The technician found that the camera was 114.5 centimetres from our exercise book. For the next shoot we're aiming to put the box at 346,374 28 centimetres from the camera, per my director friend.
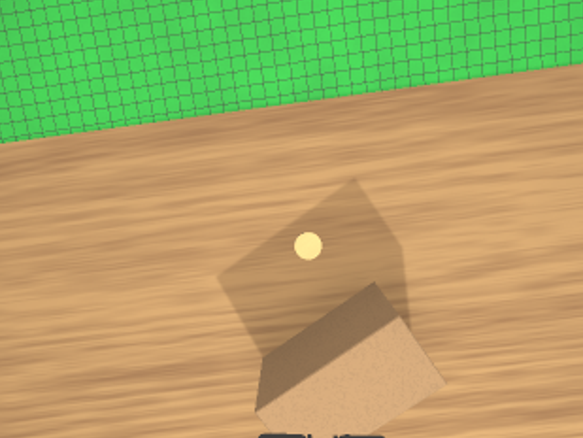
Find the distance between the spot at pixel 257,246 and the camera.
~39.4 centimetres
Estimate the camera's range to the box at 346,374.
~30.5 centimetres
